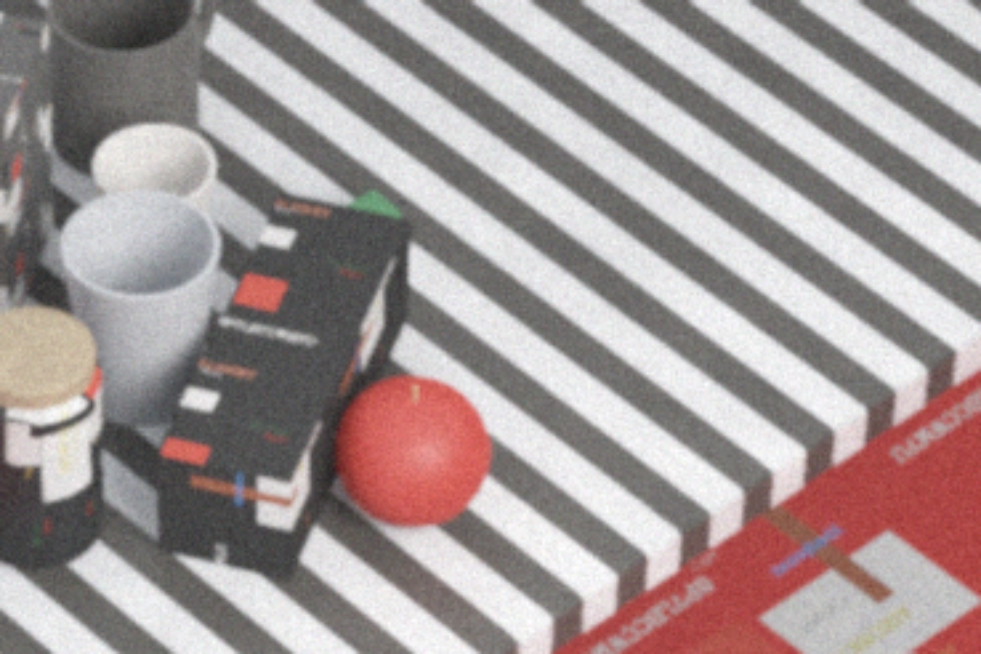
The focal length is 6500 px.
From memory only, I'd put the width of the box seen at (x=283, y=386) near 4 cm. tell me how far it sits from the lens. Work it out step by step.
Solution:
Actual size ≈ 8.1 cm
Edge pixels: (208, 351), (344, 412)
Apparent size = √((344 − 208)² + (412 − 351)²) = 149 px
Depth = focal length × actual size / apparent size = 6500 × 8.1 / 149 = 353.4 cm
